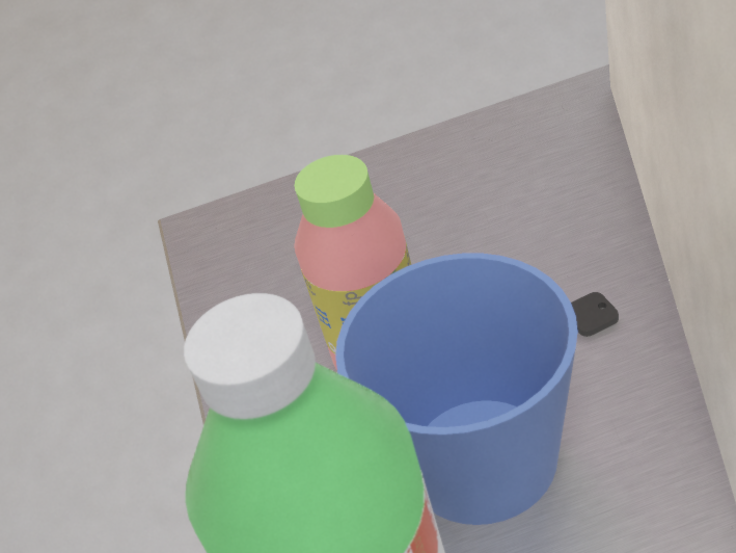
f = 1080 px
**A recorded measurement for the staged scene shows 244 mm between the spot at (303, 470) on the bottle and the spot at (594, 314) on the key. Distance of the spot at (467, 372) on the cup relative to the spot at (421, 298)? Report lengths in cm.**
4.3 cm

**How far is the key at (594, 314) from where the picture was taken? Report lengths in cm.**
48.3 cm

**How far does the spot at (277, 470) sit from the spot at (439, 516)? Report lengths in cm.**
17.1 cm

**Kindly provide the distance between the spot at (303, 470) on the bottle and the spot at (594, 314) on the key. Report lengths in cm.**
24.4 cm

